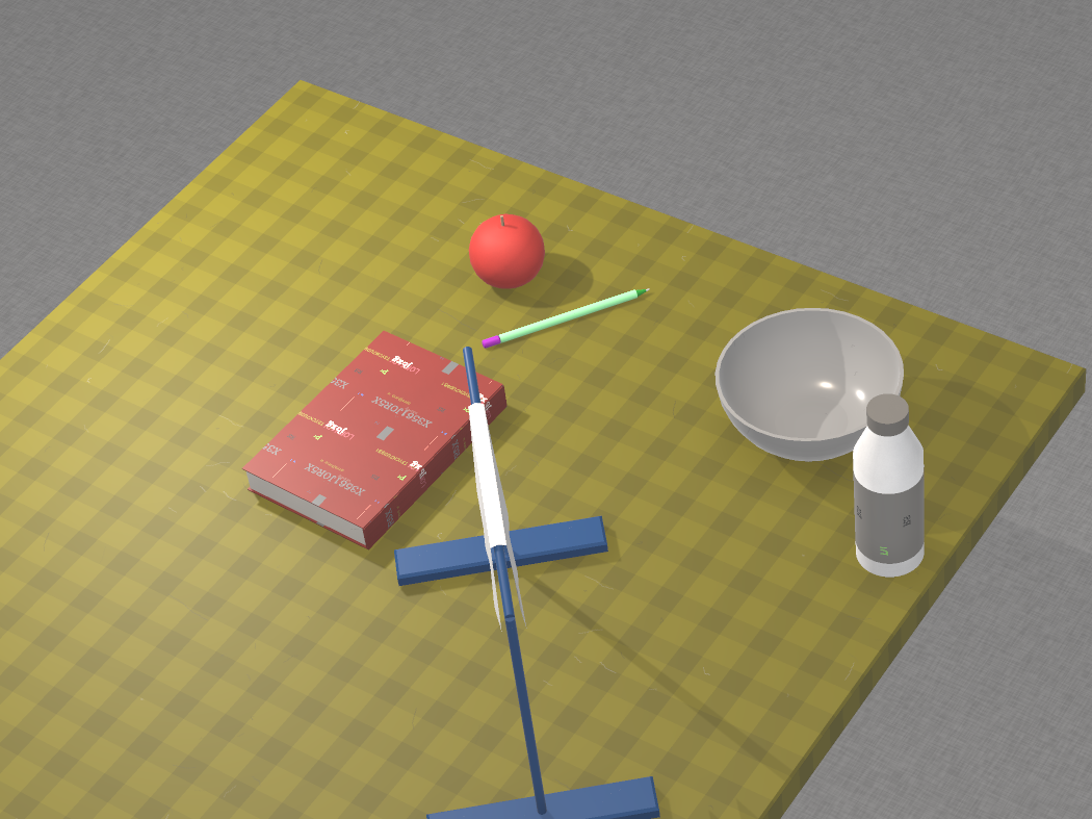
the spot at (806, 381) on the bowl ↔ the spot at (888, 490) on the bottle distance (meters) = 0.23
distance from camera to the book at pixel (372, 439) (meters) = 2.18
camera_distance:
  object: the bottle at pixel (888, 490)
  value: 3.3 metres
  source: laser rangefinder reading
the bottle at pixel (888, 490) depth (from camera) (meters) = 3.3
